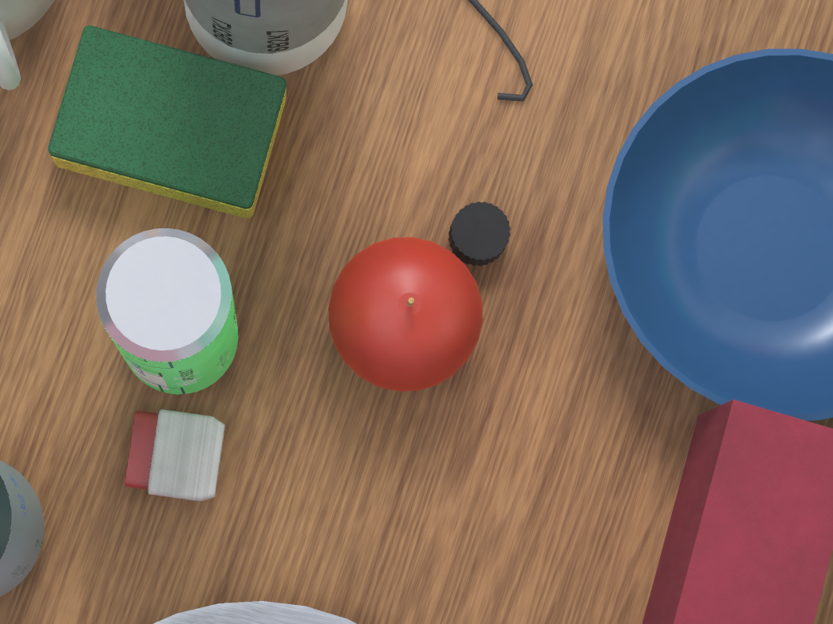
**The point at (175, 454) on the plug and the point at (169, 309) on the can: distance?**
5.2 inches.

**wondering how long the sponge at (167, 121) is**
3.8 inches.

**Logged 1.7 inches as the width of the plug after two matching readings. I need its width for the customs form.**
1.7 inches.

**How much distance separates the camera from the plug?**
38.3 inches.

